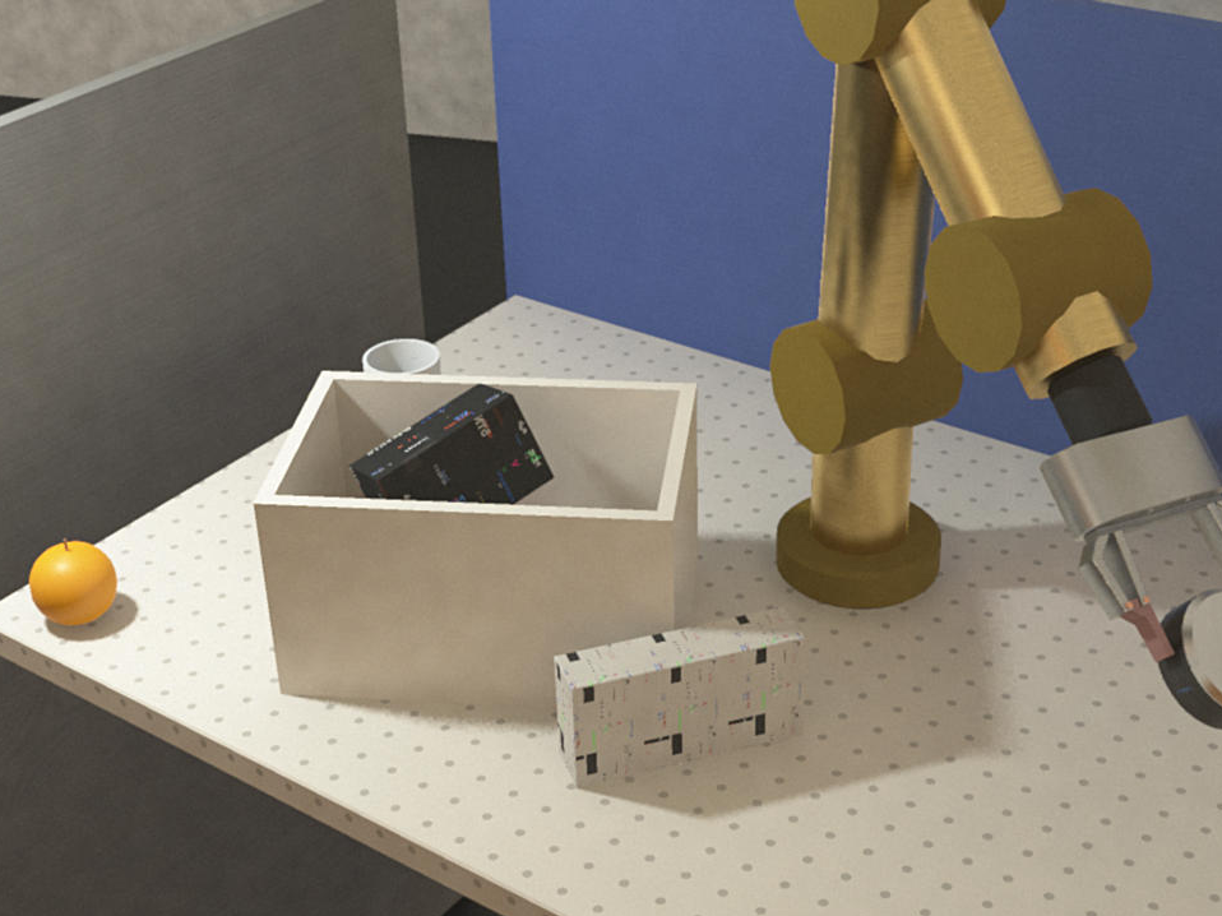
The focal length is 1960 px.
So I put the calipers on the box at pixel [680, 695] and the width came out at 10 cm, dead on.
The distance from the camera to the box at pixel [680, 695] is 143 cm.
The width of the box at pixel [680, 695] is 10 cm.
